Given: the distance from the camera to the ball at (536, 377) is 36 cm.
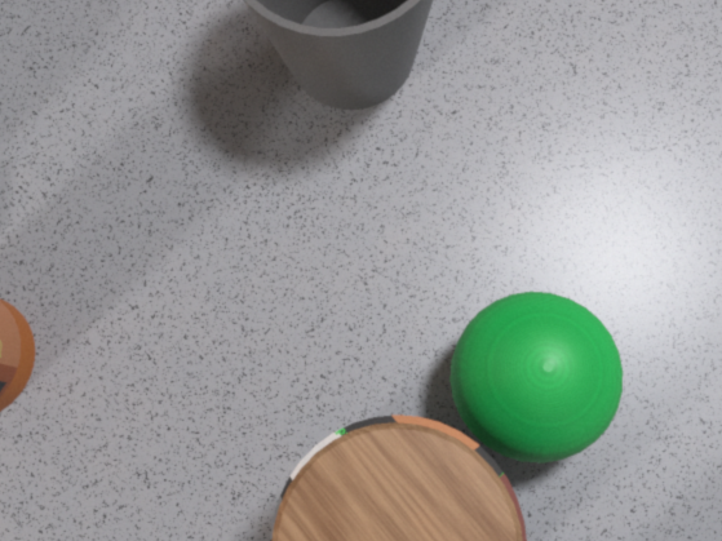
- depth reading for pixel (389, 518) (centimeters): 31
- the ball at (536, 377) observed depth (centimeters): 36
